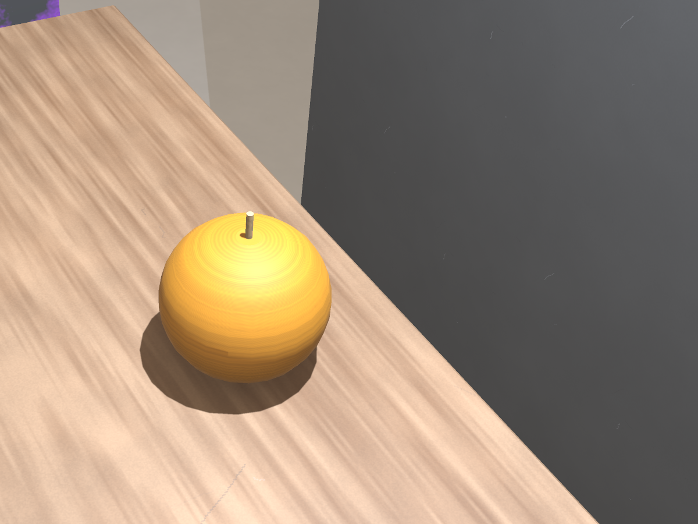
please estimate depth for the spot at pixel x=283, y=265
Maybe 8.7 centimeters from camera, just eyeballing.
35.6 centimeters

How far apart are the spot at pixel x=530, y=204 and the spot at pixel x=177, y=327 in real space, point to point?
26.4 centimeters

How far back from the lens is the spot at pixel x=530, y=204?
56.6 centimeters

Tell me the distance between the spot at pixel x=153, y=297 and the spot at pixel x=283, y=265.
8.1 centimeters

